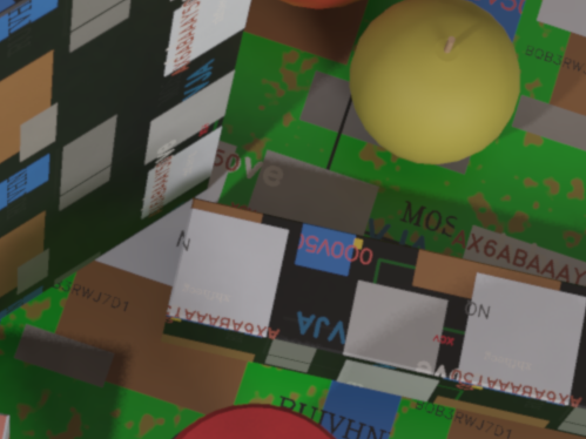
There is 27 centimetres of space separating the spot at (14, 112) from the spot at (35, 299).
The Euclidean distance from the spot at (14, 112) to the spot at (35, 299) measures 27 centimetres.
